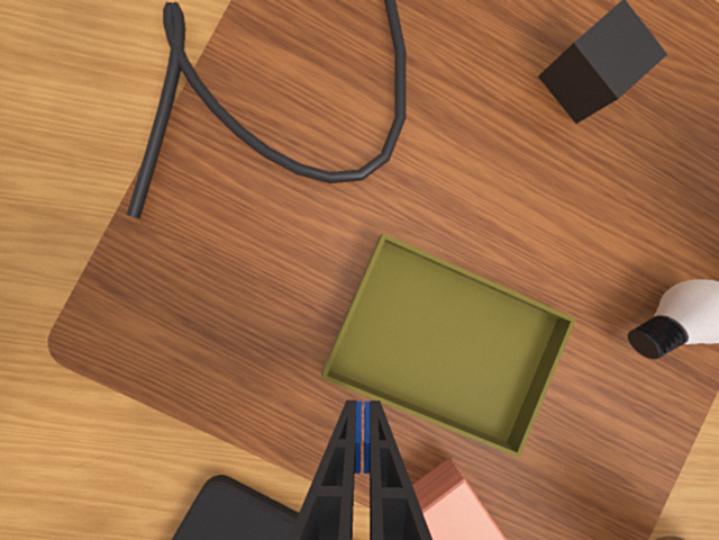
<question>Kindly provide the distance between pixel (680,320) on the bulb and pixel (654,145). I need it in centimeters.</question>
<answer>It comes to 9.8 cm.</answer>
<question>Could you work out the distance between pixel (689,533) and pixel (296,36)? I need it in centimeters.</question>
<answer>About 35.3 cm, straight-line.</answer>
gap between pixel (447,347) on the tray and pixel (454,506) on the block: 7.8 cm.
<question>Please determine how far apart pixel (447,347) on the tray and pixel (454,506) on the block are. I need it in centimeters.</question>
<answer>It comes to 7.8 cm.</answer>
